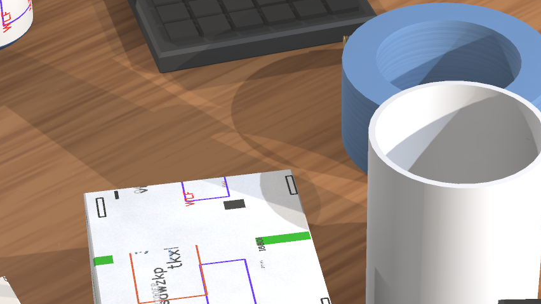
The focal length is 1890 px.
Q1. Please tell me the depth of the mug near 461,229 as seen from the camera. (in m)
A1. ~0.814 m

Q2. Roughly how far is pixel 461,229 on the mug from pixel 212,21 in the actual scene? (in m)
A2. ~0.302 m

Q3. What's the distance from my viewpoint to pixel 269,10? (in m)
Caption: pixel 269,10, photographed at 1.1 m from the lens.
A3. 1.1 m

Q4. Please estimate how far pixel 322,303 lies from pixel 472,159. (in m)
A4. ~0.131 m

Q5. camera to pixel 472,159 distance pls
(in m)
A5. ~0.904 m

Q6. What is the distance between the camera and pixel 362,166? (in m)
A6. ~1.002 m

